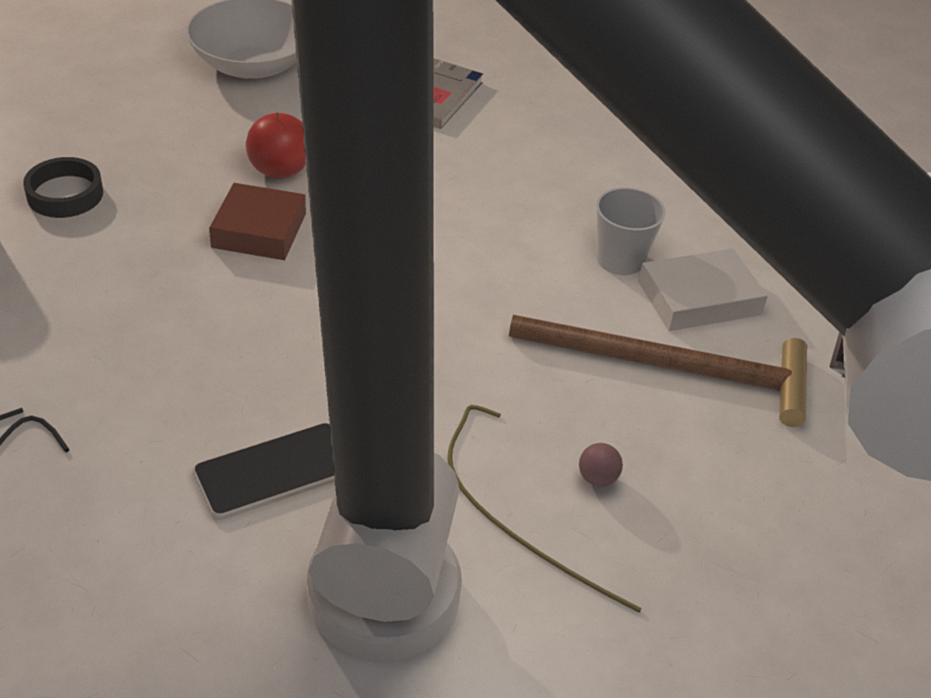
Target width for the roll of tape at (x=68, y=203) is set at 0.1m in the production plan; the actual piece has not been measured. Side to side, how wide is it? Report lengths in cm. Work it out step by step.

Depth ~ 145.8 cm
Edges: (25, 193), (101, 181)
Apparent size = sqrt((101 - 25)**2 + (193 - 181)**2) = 77 px
Focal length ~ 1210 px
Actual size = depth * apparent size / focal length = 145.8 * 77 / 1210 = 9.3 cm
